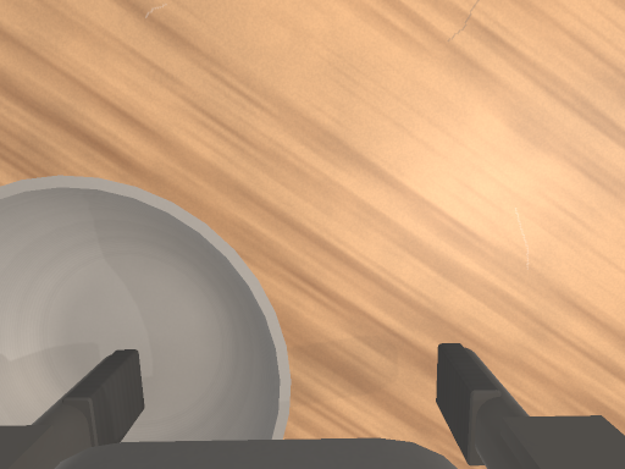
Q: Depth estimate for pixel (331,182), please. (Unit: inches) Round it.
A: 5 inches
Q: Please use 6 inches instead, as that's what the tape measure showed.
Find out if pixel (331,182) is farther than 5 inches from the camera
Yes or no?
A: Yes
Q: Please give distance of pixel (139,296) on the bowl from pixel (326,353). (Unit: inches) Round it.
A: 3 inches
